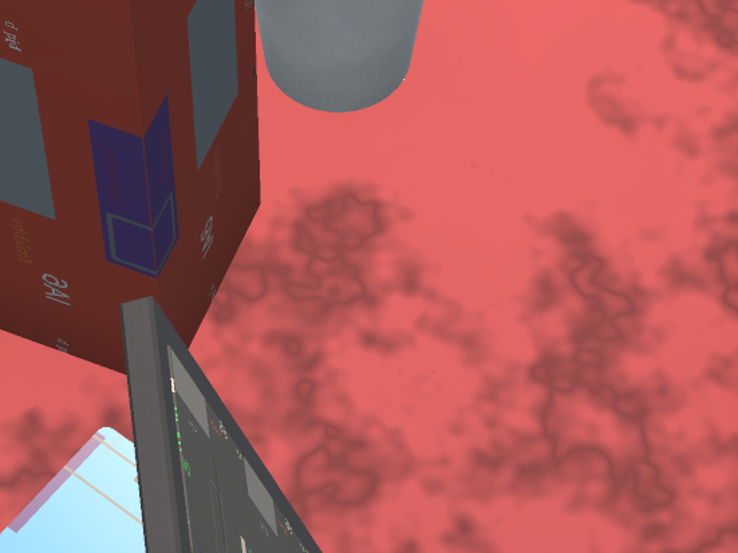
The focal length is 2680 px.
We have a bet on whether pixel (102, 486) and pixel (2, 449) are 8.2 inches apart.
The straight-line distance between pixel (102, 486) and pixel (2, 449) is 1.3 inches.
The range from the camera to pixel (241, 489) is 25.5 inches.
